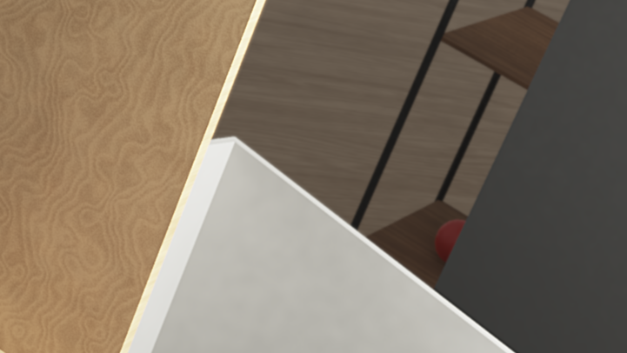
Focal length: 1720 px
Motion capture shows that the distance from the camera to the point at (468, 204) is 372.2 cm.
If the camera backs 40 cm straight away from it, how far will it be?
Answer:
412.2 cm
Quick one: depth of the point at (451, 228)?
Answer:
about 204.5 cm
